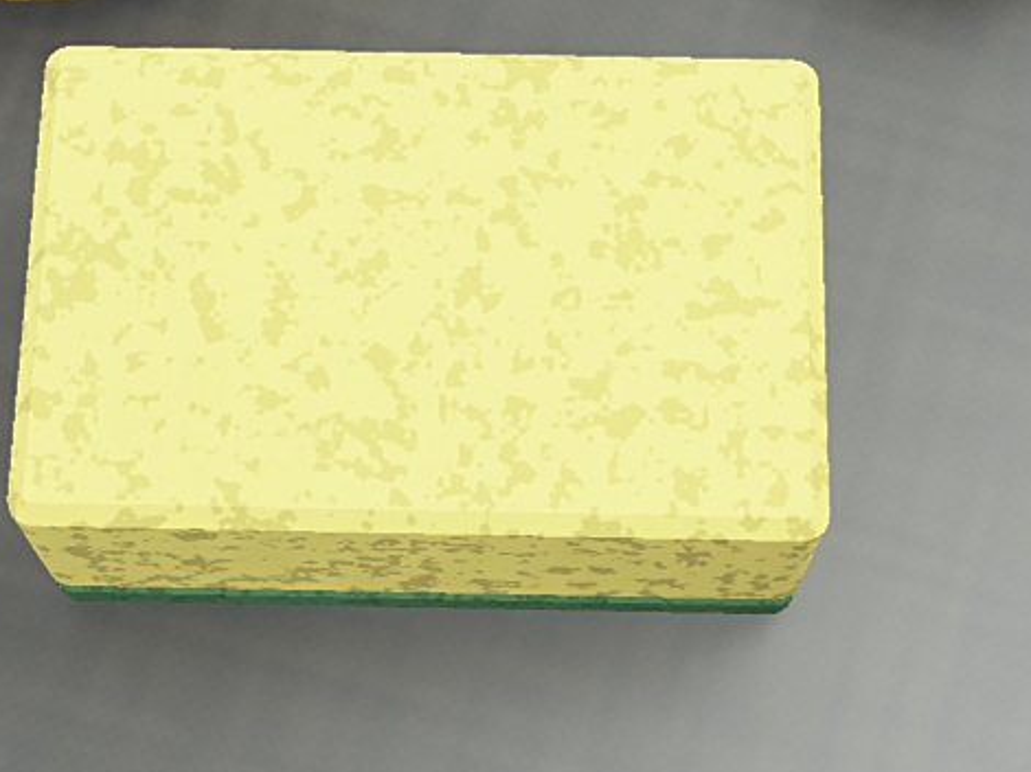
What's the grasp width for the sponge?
3.5 inches
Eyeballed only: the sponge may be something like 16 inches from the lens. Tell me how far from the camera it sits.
10.2 inches
